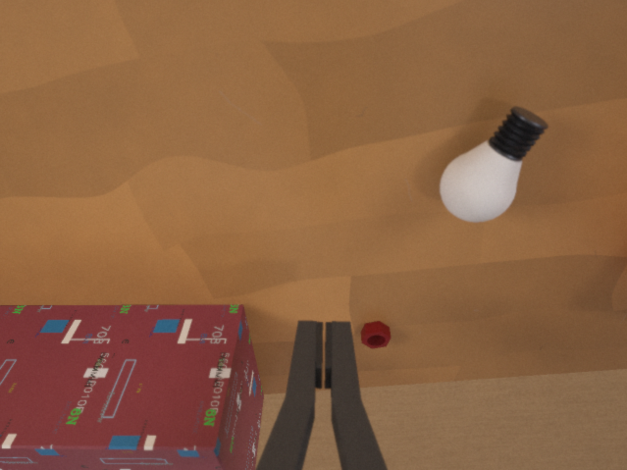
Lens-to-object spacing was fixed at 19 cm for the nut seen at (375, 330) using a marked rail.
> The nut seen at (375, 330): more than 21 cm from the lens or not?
No.
